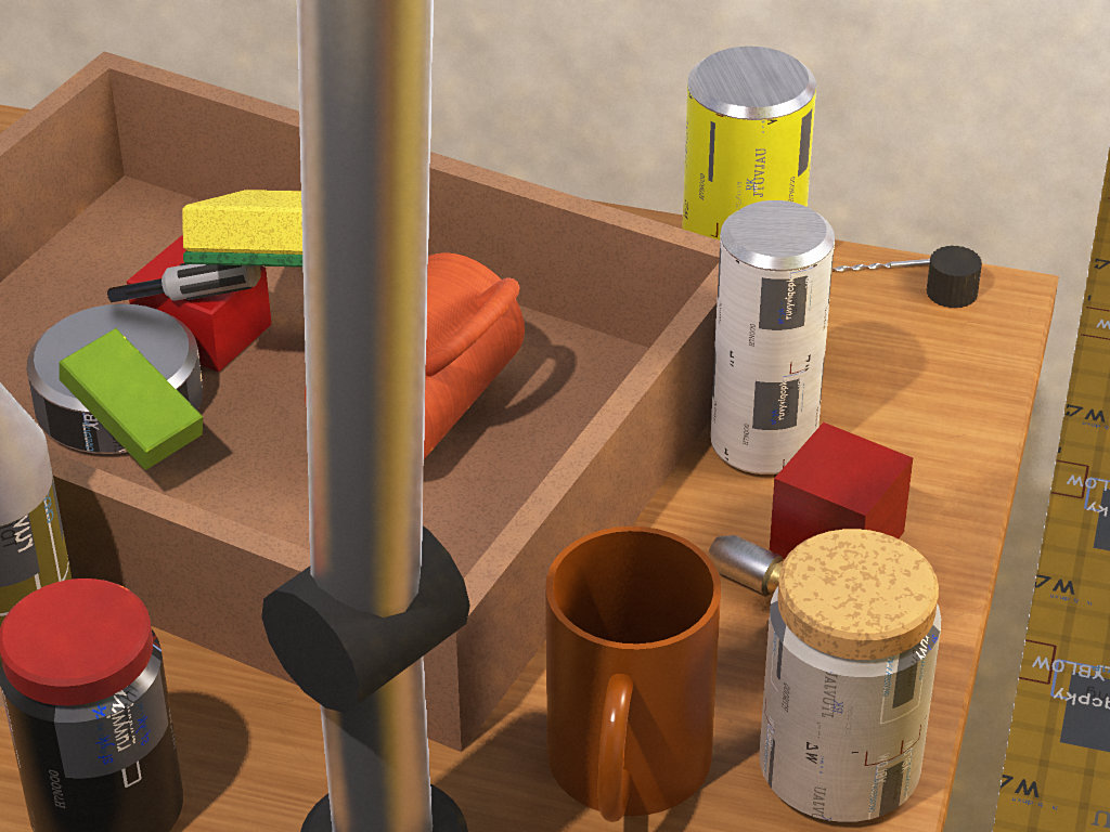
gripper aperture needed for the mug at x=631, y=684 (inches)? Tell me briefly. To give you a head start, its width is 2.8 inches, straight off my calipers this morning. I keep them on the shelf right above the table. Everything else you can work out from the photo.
2.8 inches

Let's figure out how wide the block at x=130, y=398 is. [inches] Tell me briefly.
1.5 inches

